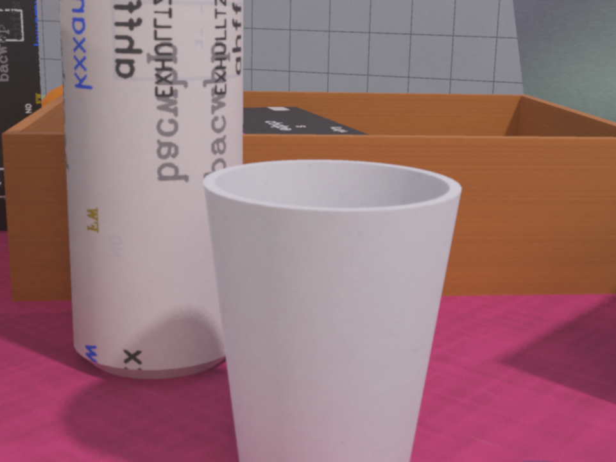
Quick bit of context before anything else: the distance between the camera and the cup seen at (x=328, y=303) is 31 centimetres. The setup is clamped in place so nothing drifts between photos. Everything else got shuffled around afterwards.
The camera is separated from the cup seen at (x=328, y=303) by 31 centimetres.
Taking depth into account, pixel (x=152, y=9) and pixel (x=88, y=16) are 3 centimetres apart.
